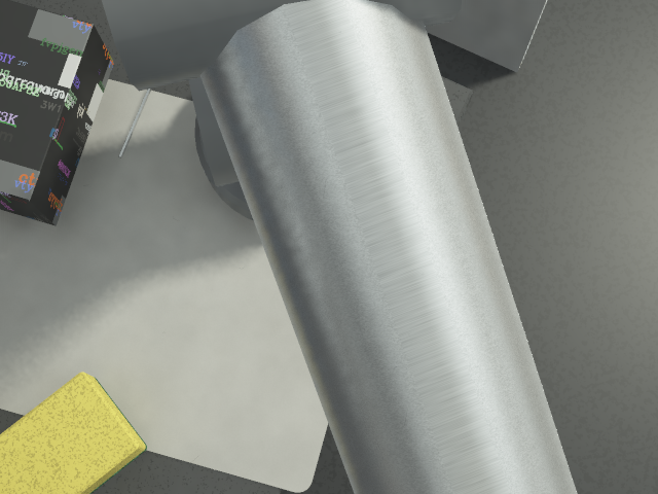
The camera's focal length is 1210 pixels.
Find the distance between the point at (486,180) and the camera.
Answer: 150.4 centimetres
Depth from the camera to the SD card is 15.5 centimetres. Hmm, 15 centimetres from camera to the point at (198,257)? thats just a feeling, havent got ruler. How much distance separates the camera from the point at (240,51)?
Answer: 37.2 centimetres
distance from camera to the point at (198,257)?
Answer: 87.3 centimetres
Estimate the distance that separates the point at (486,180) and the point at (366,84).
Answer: 114.9 centimetres
